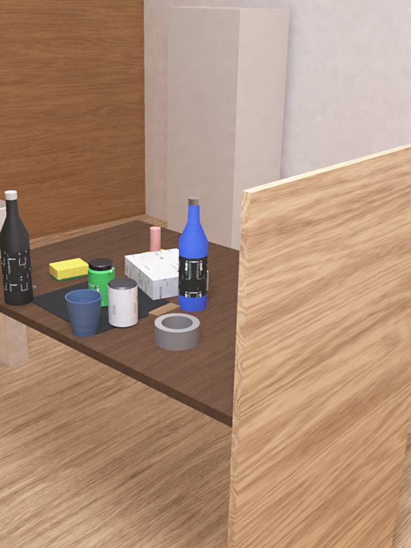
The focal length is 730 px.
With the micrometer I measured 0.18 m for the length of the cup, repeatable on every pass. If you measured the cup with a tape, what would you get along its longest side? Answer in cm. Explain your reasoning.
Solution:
True size = 18.0 cm (from the question)
No estimate is needed, so the answer is 18.0 cm.
